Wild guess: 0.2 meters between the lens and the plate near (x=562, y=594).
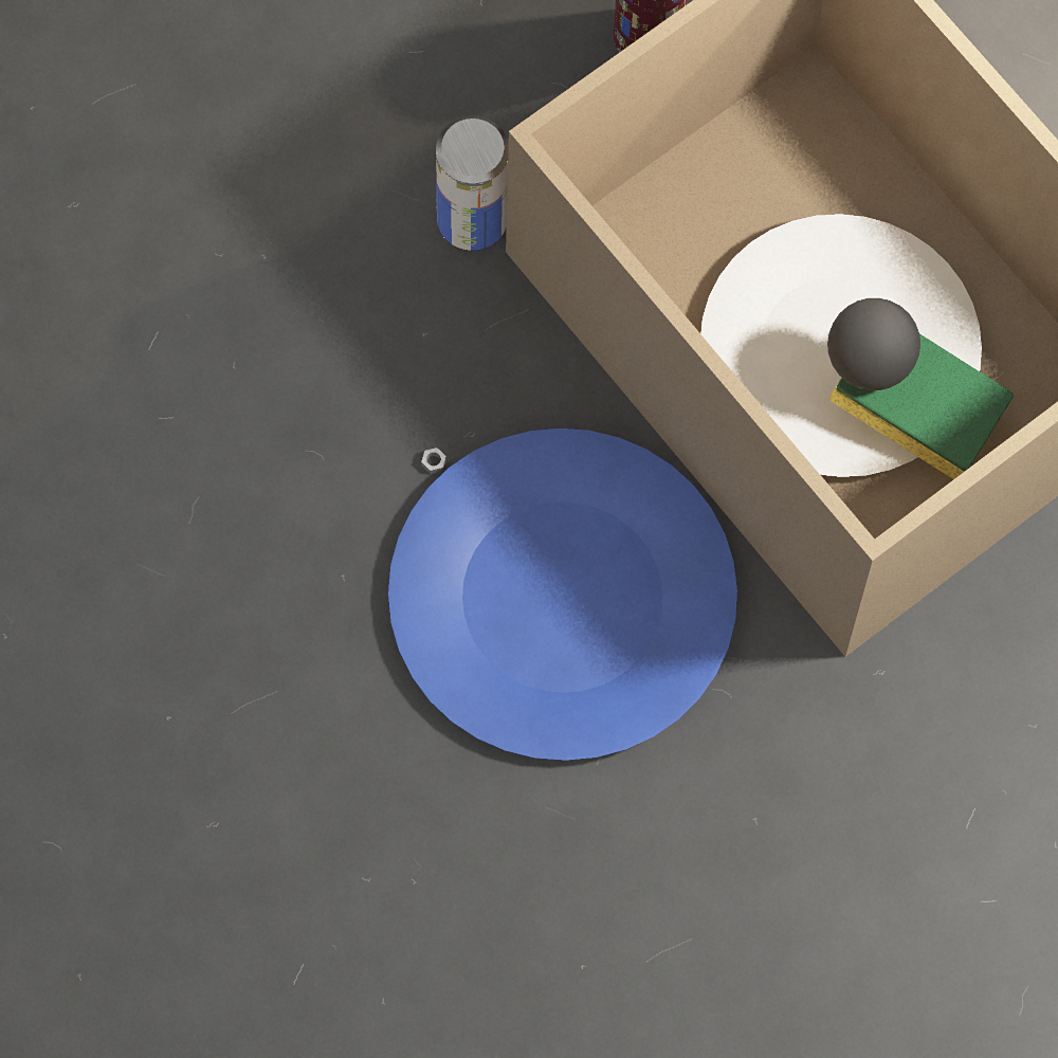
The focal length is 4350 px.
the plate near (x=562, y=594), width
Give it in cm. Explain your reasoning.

Depth ~ 315.0 cm
Endpoints: (395, 552), (730, 636)
Apparent span = sqrt((730 - 395)**2 + (636 - 552)**2) = 345 px
Physical span = depth * apparent span / focal length = 315.0 * 345 / 4350 = 25.0 cm
